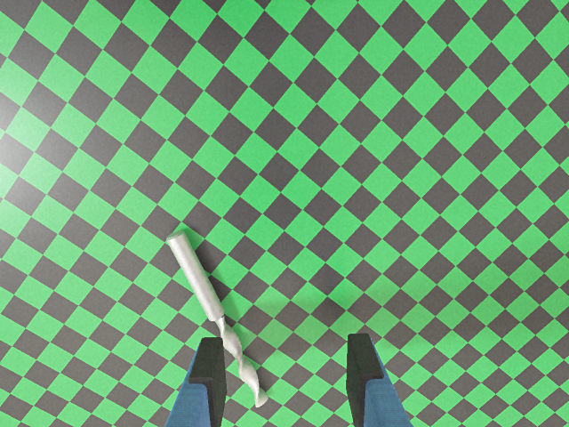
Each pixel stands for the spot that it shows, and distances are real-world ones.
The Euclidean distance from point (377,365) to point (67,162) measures 10 cm.
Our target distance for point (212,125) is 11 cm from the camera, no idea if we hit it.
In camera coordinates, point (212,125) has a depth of 10.6 cm.
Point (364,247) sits 12 cm from the camera.
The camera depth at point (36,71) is 9.9 cm.
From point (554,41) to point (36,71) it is 13.9 cm.
